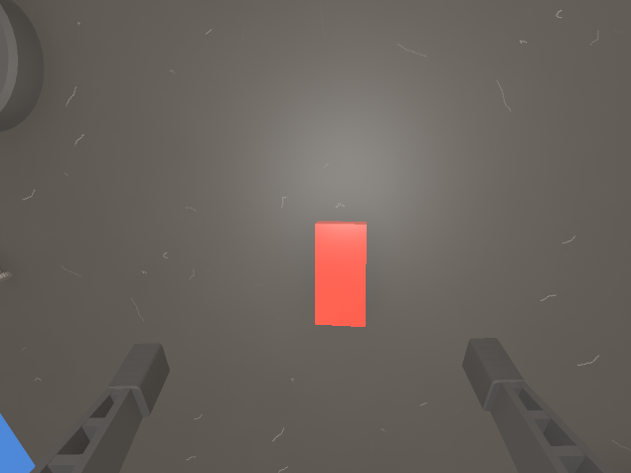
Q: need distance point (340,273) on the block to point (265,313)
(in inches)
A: Just about 2.4 inches.
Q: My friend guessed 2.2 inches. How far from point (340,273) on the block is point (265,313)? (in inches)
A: I'd say 2.4 inches.
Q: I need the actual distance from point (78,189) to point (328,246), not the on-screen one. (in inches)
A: 6.9 inches
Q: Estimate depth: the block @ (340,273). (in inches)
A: About 7.8 inches from the camera.
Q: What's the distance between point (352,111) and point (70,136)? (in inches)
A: Somewhere around 7.3 inches.
